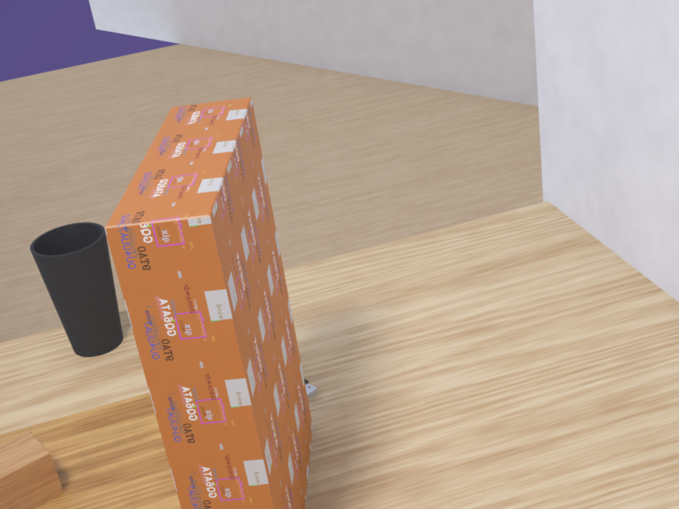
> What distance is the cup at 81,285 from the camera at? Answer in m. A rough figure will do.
roughly 0.88 m
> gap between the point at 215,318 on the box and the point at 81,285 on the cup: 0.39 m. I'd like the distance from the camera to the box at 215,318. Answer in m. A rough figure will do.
roughly 0.52 m
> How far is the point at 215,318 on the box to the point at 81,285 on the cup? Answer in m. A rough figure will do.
0.39 m
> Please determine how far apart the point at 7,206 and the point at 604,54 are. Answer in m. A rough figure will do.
roughly 2.85 m
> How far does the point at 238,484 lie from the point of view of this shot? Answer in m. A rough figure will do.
roughly 0.57 m
